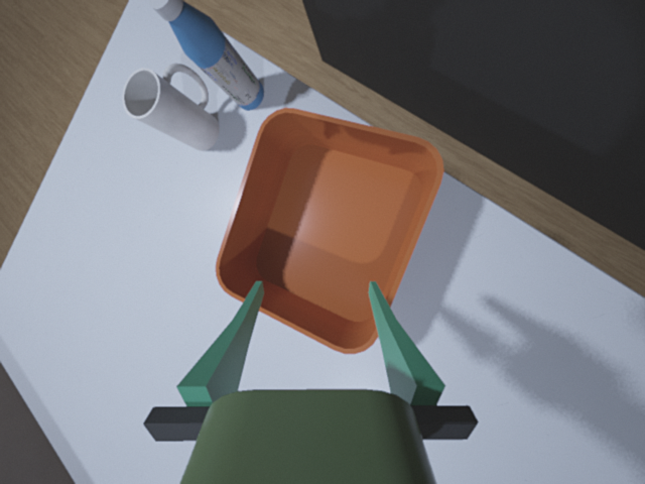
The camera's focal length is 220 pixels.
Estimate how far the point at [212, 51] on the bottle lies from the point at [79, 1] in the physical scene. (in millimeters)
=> 2262 mm
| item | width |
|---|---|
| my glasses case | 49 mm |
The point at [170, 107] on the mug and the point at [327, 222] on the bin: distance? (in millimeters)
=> 268 mm
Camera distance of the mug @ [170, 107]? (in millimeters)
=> 304 mm
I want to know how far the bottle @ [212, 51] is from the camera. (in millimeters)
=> 267 mm
